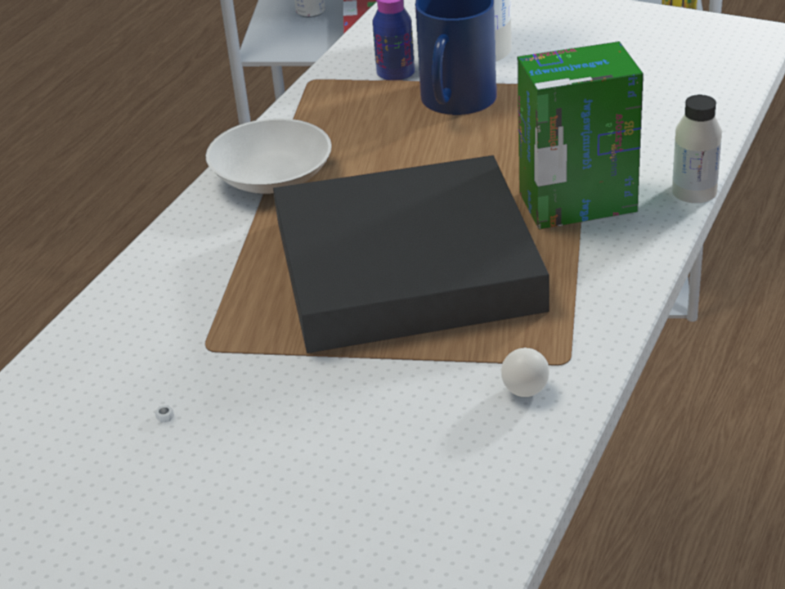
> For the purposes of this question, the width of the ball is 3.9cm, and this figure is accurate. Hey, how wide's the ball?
3.9cm
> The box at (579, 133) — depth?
133.9cm
